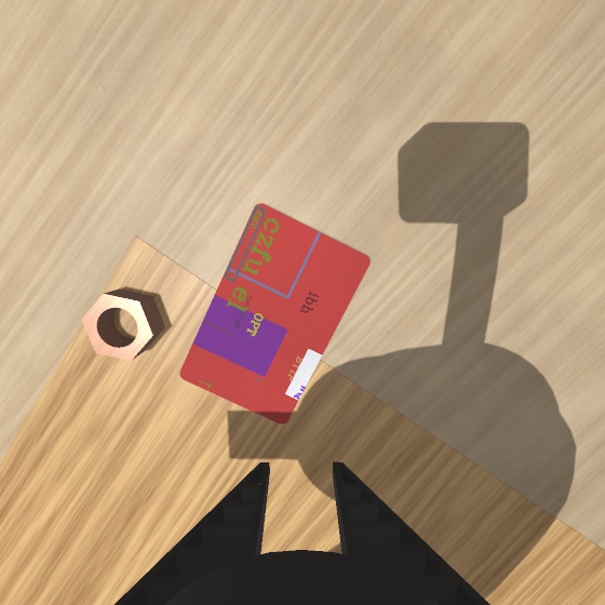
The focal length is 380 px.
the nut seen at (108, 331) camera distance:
161 mm
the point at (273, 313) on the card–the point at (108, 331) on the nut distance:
71 mm
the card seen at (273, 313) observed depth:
164 mm
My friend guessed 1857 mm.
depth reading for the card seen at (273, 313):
164 mm
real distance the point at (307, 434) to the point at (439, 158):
133 mm
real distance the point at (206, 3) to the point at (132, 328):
134 mm
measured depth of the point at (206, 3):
144 mm
